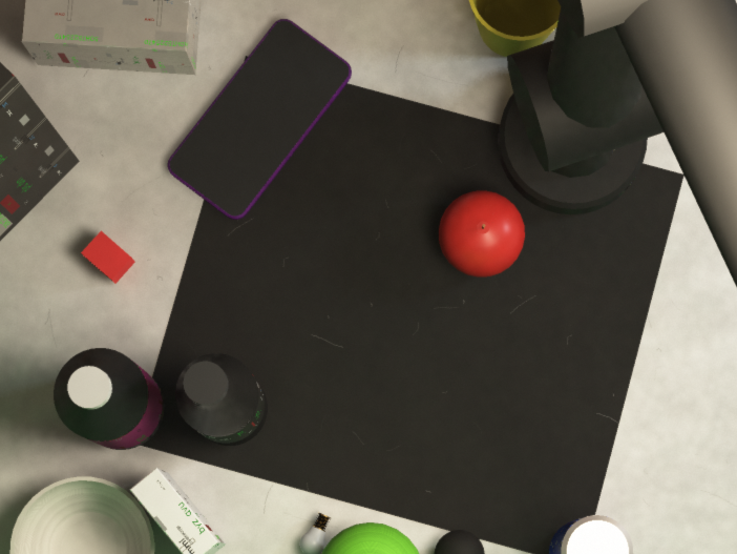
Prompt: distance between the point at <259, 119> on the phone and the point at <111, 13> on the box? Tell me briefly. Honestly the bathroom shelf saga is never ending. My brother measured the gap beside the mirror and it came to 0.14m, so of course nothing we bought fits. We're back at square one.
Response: approx 0.15m

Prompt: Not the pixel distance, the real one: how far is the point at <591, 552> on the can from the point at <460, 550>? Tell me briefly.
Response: Roughly 0.13m in a straight line.

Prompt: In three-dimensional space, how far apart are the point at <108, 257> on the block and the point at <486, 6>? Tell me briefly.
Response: Approximately 0.37m.

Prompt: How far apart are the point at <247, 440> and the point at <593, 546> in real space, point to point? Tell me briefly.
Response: roughly 0.3m

